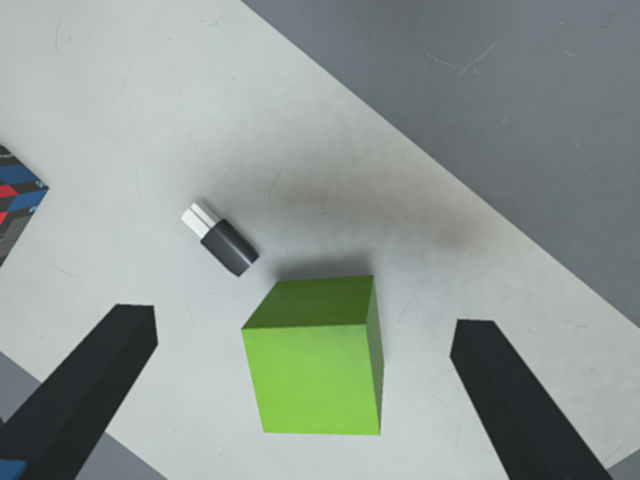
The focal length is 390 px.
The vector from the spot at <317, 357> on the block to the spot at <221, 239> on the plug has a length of 7.7 cm.
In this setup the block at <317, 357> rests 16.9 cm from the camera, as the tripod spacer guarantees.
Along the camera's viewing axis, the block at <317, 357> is 16.9 cm out.
